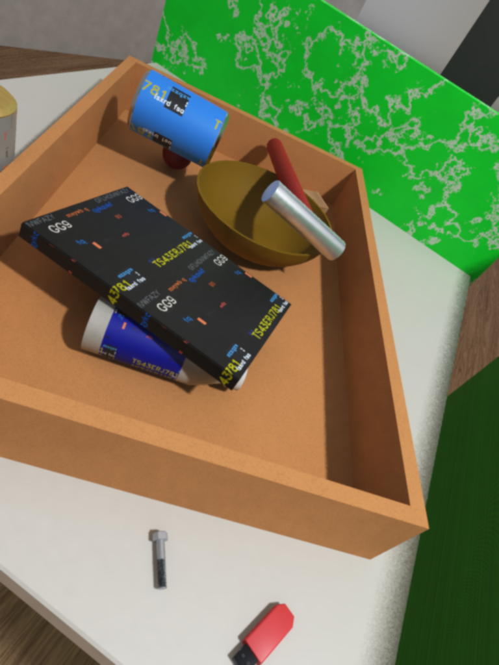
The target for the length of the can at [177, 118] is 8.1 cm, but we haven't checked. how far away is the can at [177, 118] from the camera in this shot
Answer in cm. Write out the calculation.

Real span ~ 10.8 cm
Edges: (134, 96), (219, 140)
Apparent span = sqrt((219 - 134)**2 + (140 - 96)**2) = 96 px
Focal length ~ 450 px
Depth = focal length * real span / apparent span = 450 * 10.8 / 96 = 50.6 cm
